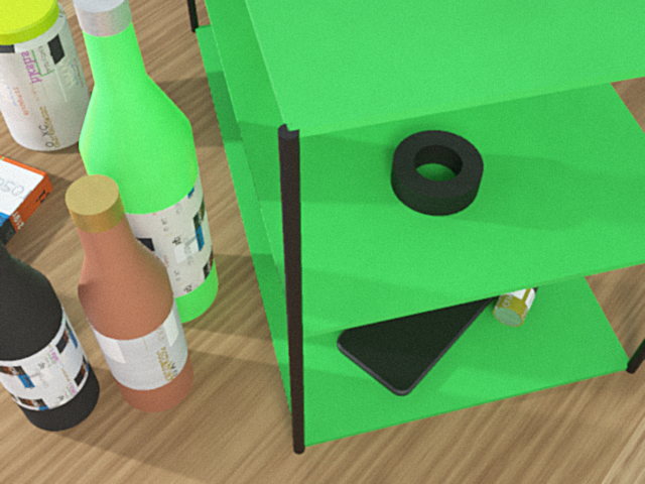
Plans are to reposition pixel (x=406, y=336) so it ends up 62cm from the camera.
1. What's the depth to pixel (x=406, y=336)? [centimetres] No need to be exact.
64
